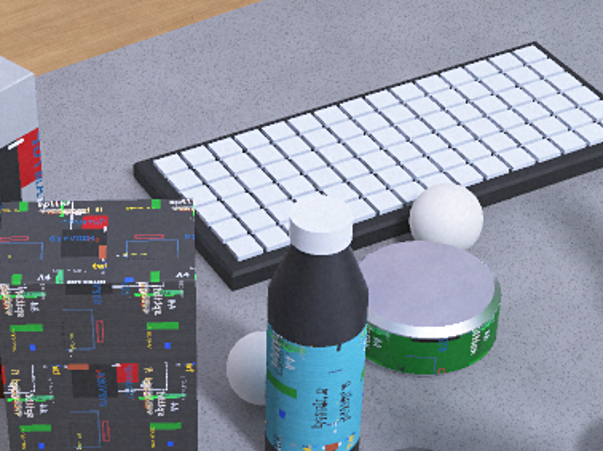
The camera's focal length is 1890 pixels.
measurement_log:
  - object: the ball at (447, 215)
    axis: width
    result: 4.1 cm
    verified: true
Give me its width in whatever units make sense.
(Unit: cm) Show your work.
True span = 4.1 cm (given)
Answer: 4.1 cm
